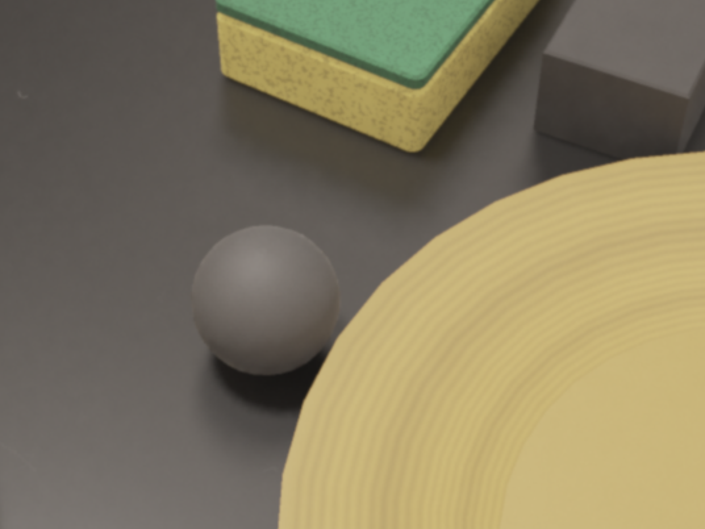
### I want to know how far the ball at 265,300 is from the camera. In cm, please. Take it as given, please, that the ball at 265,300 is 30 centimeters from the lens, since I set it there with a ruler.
30 centimeters

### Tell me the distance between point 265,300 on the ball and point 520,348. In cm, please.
6 centimeters

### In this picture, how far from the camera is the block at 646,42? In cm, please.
35 centimeters

